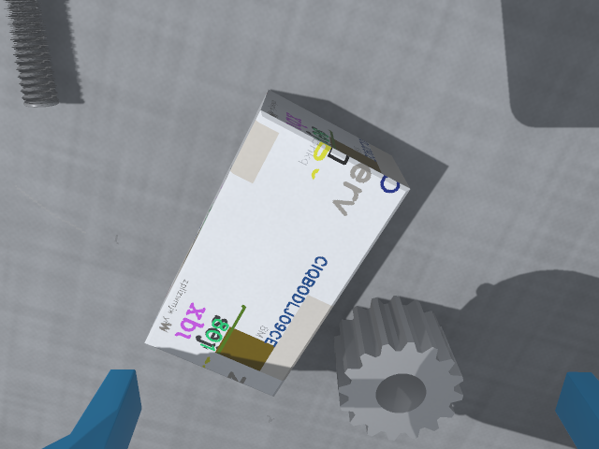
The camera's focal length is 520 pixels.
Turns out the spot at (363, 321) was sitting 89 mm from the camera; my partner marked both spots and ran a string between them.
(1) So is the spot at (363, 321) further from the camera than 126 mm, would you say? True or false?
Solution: False.
